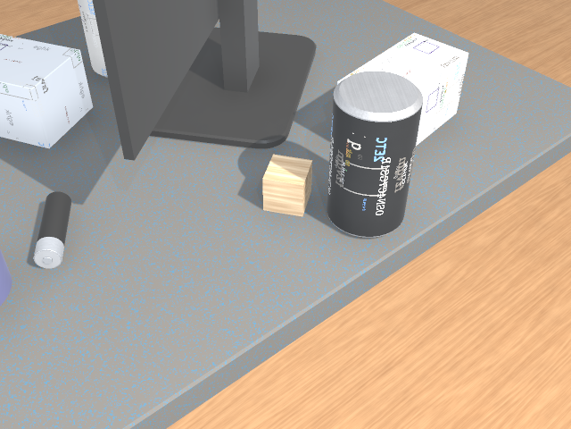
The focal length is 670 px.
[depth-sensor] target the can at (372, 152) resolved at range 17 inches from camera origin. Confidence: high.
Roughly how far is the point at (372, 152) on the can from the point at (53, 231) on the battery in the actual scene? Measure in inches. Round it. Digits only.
9
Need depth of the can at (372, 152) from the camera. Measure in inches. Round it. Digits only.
17
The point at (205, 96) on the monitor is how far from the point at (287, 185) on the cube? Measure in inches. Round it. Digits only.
7
